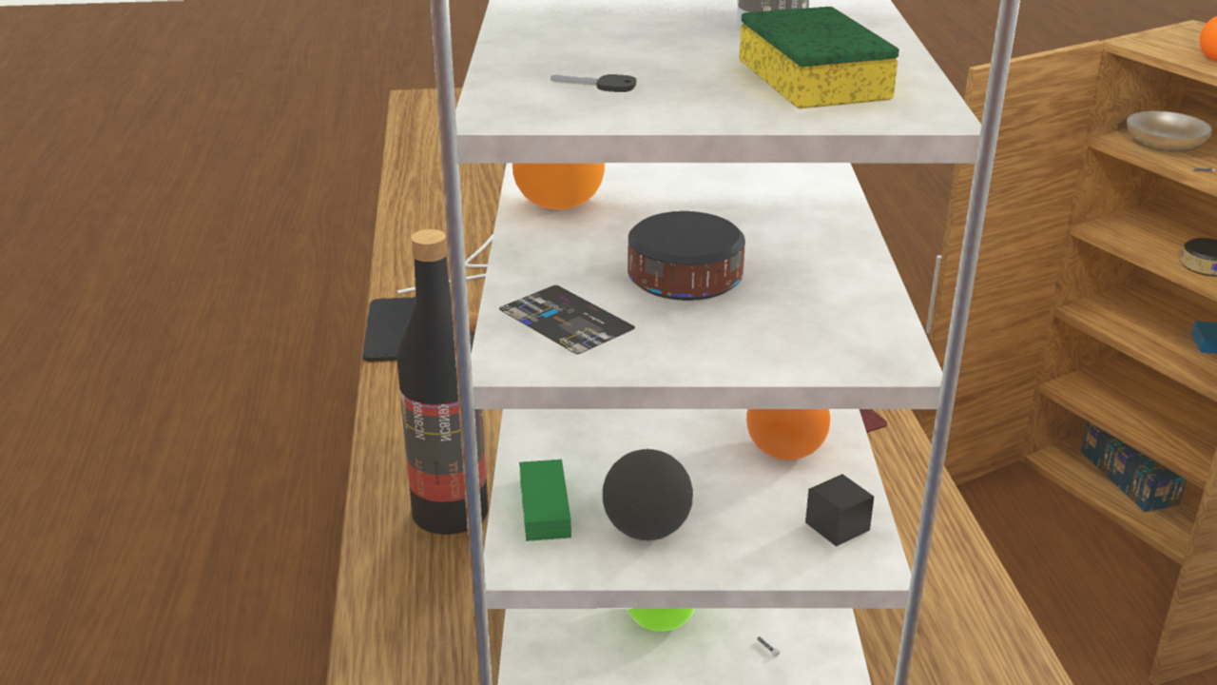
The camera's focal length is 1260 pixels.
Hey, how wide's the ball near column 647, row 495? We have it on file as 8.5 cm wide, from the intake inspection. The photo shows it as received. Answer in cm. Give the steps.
True span ≈ 8.5 cm (given)
Answer: 8.5 cm
